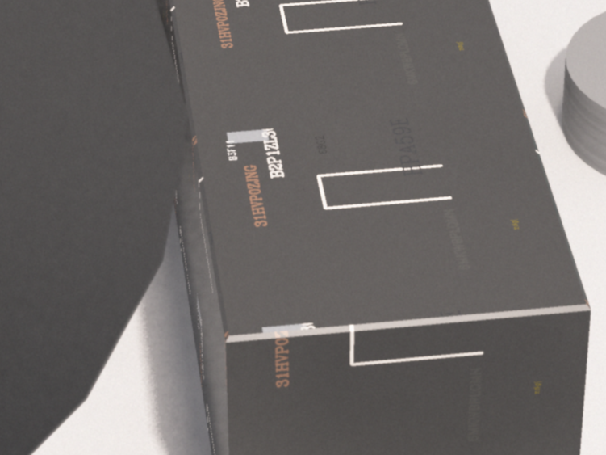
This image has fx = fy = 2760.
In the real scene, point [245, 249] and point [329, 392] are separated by 3.2 cm, point to point.
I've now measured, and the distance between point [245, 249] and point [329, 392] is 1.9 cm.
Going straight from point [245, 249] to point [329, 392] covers 1.9 cm.
